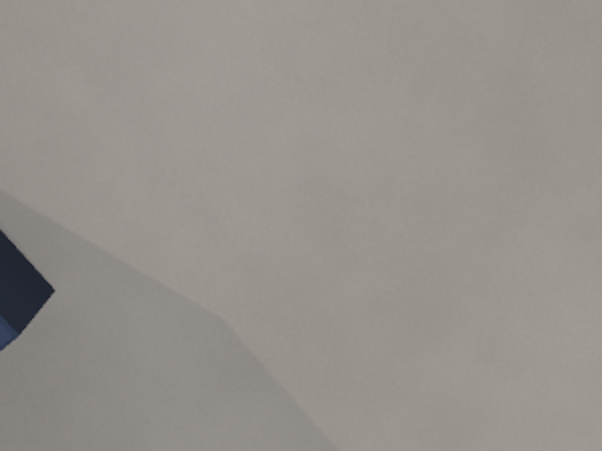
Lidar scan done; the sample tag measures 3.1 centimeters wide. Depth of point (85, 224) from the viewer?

31.1 centimeters

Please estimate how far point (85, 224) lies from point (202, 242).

2.7 centimeters

